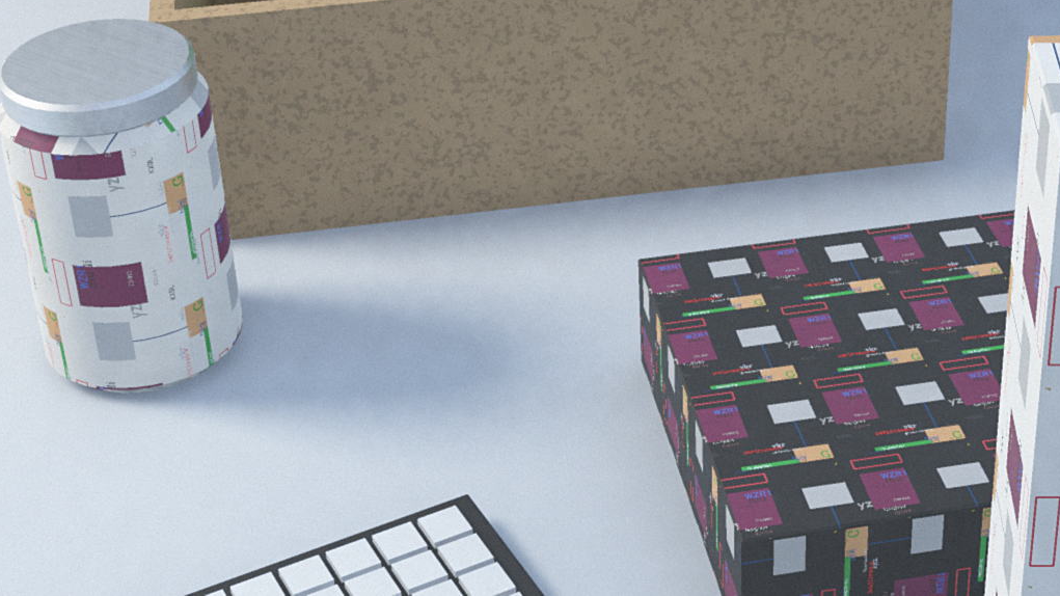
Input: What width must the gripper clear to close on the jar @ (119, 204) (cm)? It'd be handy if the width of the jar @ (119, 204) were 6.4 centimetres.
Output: Around 8.5 centimetres
